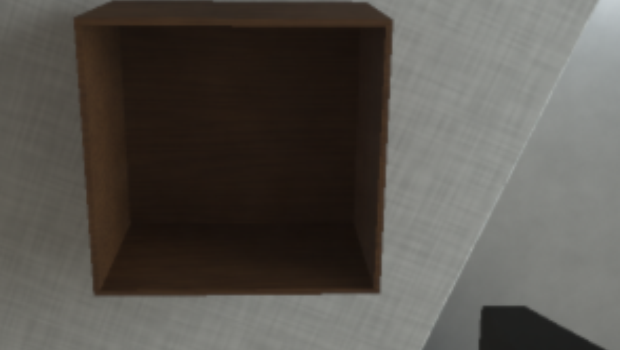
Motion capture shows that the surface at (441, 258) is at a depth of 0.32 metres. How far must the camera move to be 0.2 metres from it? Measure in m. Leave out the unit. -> 0.12
